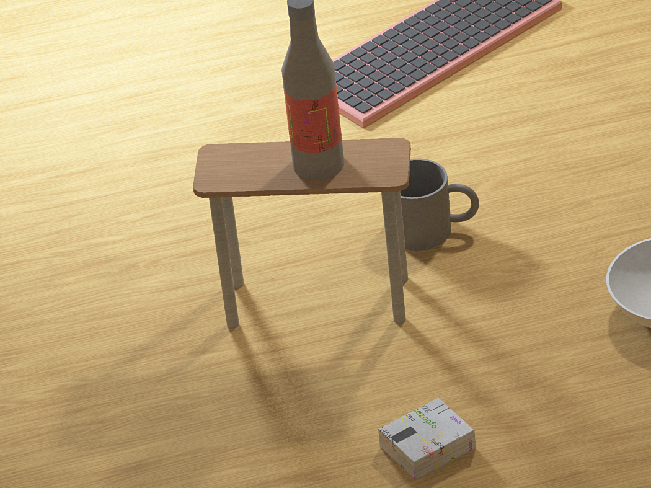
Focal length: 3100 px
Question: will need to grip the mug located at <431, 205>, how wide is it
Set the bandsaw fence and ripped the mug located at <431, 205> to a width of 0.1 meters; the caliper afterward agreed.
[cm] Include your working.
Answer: True size = 10.0 cm, as given
There's nothing to calculate: the width is 10.0 cm.
